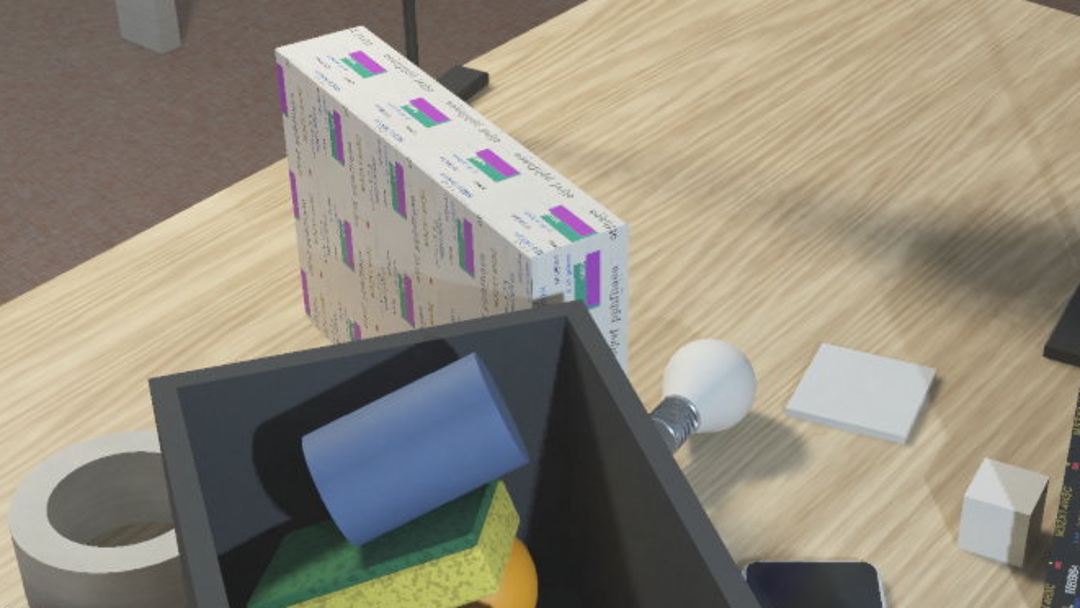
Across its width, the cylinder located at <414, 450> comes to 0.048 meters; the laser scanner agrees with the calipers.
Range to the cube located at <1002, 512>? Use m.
Around 0.889 meters.
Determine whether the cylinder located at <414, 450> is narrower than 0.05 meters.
Yes.
